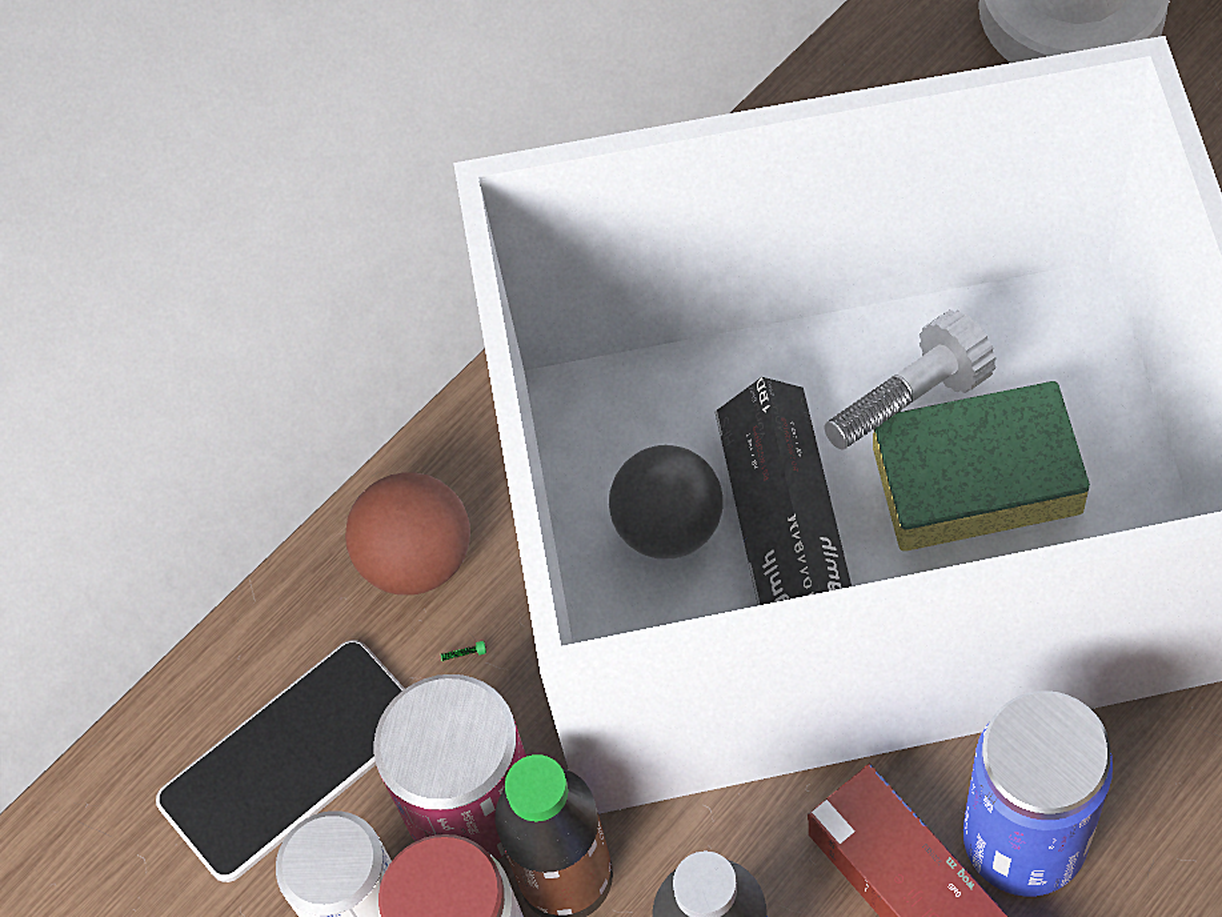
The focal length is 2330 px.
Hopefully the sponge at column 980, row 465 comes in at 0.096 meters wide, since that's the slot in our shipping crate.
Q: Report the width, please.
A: The span of the sponge at column 980, row 465 from edge to edge is 0.081 meters.
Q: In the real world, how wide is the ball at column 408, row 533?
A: For the ball at column 408, row 533, the width is 0.069 meters.
